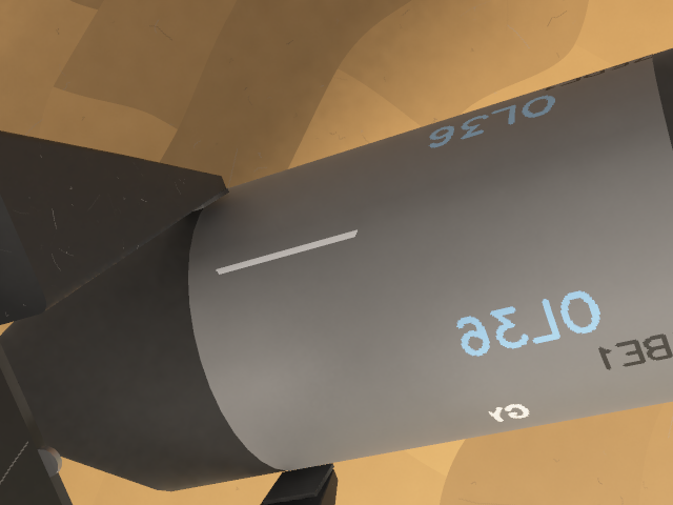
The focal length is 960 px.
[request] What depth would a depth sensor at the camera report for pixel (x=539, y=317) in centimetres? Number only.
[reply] 19.3
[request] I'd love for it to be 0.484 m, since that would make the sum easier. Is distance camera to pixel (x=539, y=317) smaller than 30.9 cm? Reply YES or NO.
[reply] YES
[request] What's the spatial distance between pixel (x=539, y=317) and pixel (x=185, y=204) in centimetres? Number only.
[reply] 7.9
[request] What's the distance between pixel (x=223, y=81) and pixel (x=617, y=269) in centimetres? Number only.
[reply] 19.7
